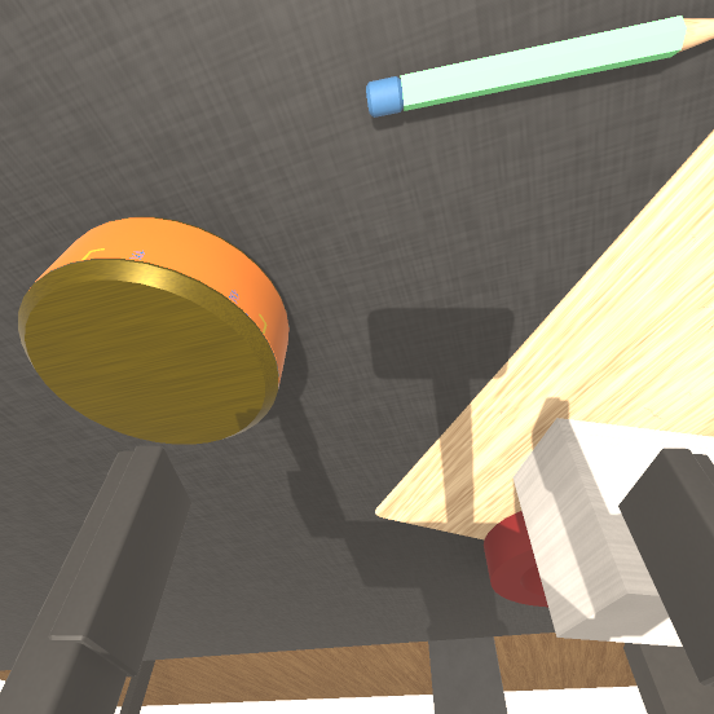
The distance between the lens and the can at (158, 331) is 13.4 centimetres.
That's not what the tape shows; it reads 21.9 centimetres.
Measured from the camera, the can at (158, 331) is 21.9 centimetres away.
